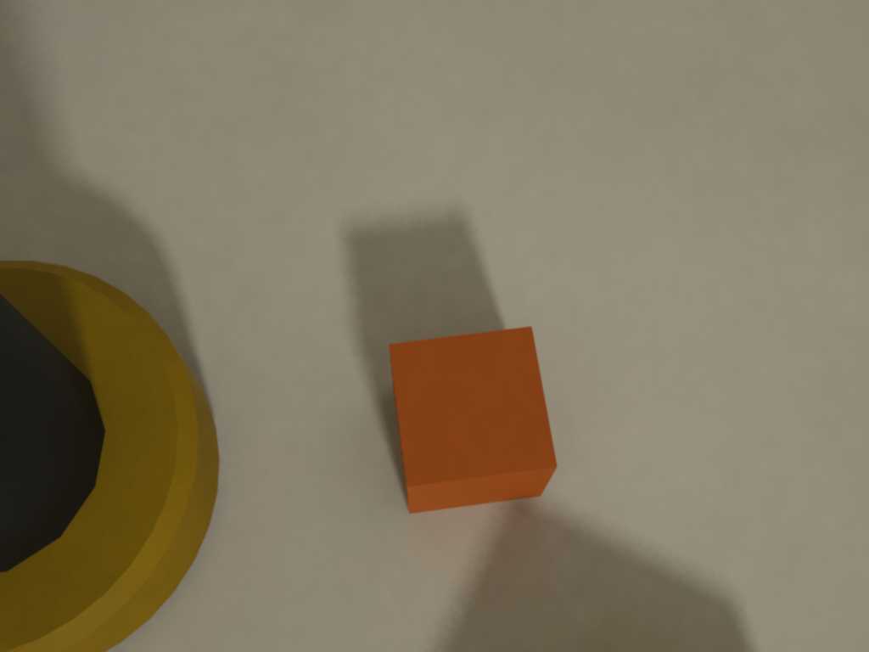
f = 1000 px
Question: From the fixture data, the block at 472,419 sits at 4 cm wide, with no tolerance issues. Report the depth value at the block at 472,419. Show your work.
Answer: Actual span ≈ 4.0 cm (given)
Endpoints: (399, 428), (546, 410)
Apparent span = sqrt((546 - 399)^2 + (428 - 410)^2) = 148 px
Depth = focal length * actual span / apparent span = 1000 * 4.0 / 148 = 27.0 cm
